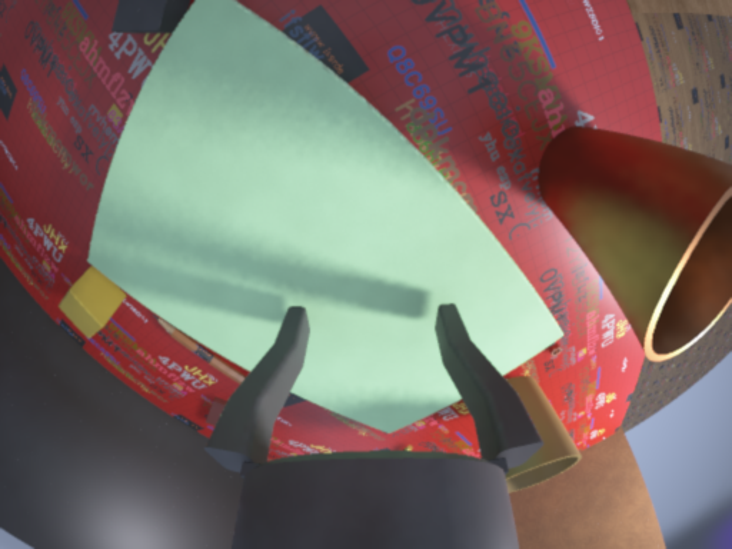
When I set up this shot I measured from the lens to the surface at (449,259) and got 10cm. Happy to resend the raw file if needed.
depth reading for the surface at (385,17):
7.1cm
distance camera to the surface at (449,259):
10cm
